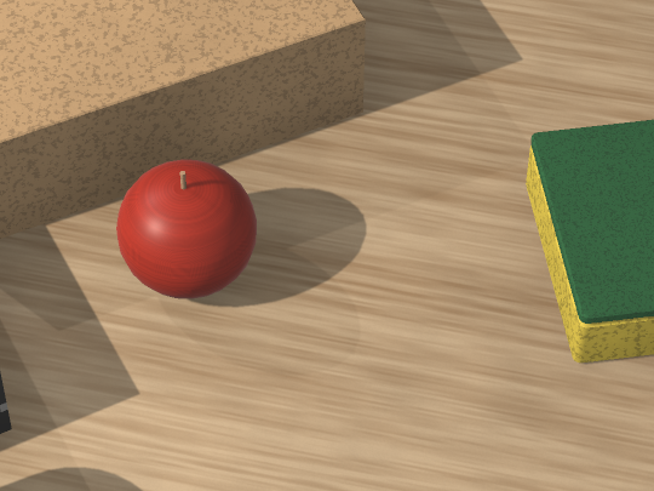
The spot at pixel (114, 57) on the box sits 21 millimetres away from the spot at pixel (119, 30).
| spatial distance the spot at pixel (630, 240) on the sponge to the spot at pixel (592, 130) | 82 millimetres |
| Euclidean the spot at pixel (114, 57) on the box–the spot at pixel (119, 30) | 21 millimetres |
